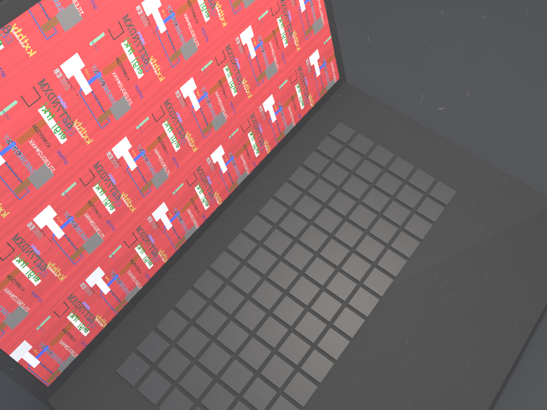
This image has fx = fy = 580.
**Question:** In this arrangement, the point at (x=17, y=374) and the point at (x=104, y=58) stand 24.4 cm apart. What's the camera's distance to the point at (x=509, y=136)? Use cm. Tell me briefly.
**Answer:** 63.3 cm.

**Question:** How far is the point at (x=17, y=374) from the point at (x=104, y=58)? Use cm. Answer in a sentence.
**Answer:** No need to estimate: it's 24.4 cm.

